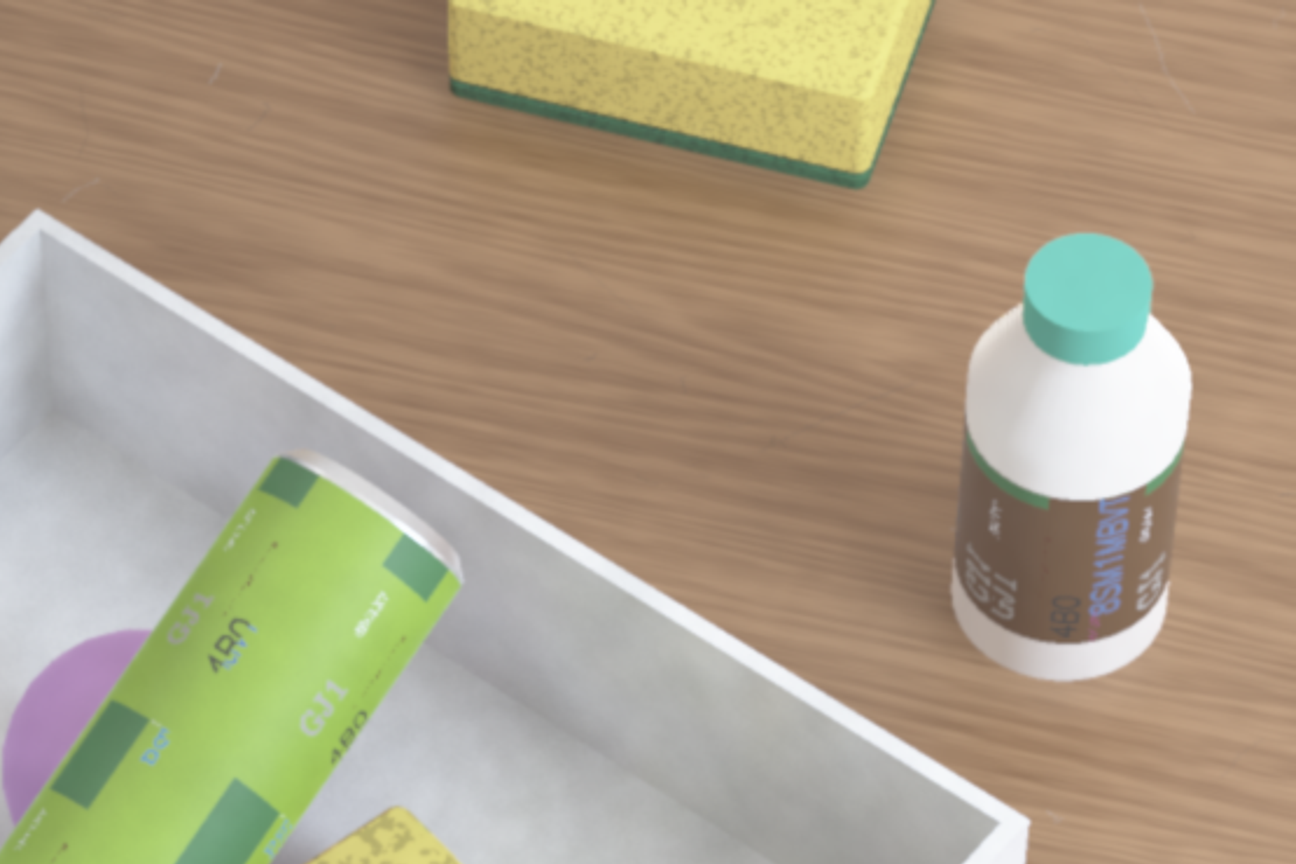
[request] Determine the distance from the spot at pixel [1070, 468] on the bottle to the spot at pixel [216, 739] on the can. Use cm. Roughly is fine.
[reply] 22 cm
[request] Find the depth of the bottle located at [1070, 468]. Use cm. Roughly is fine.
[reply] 183 cm
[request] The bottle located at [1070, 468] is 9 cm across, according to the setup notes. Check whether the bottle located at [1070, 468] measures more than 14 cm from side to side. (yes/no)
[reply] no
